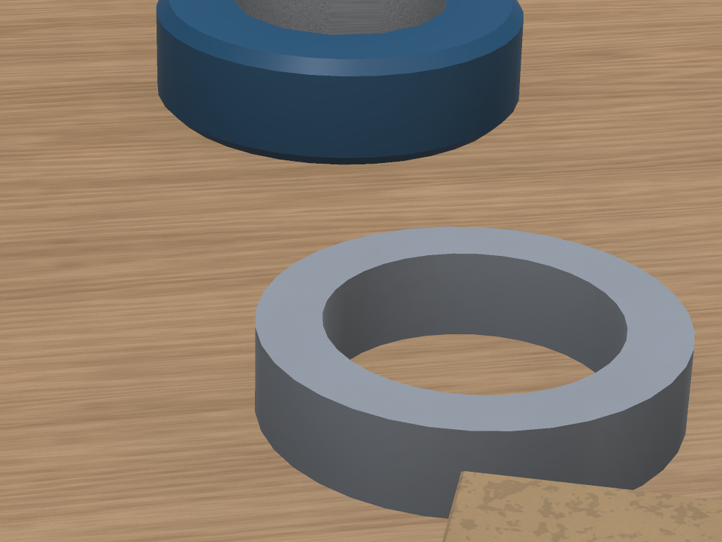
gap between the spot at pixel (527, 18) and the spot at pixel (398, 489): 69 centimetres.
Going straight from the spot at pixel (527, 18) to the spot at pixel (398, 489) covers 69 centimetres.
